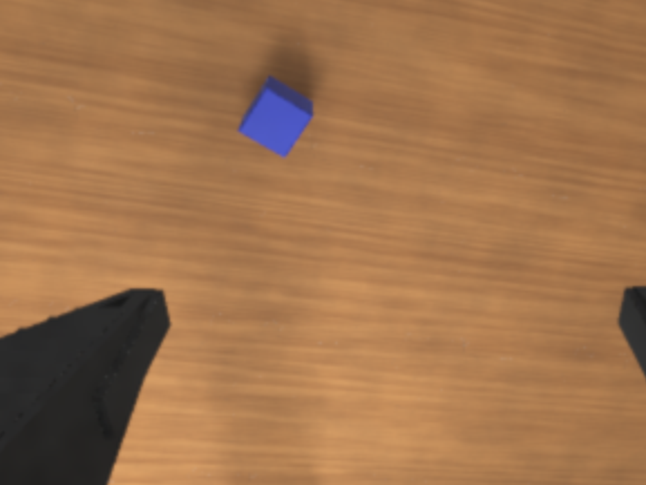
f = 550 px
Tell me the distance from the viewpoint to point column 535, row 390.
~54.3 cm

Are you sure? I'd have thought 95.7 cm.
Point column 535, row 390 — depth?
~54.3 cm

